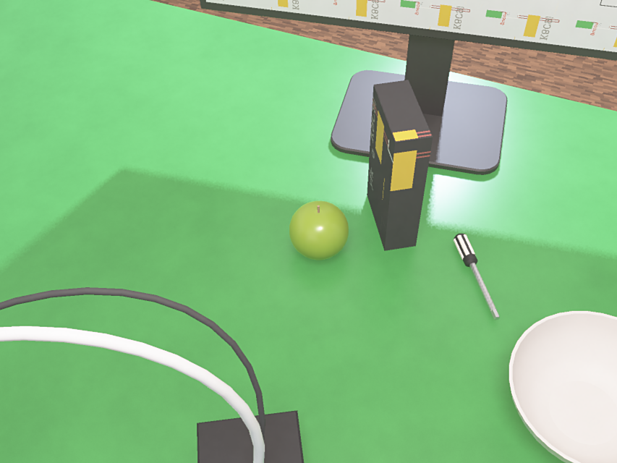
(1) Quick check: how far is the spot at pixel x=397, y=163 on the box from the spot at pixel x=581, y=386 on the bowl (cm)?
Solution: approx. 28.3 cm
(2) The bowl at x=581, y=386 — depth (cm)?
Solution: approx. 67.7 cm
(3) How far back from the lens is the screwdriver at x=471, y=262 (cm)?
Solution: approx. 76.6 cm
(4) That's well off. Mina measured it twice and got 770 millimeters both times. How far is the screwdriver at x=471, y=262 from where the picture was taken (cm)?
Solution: 77 cm
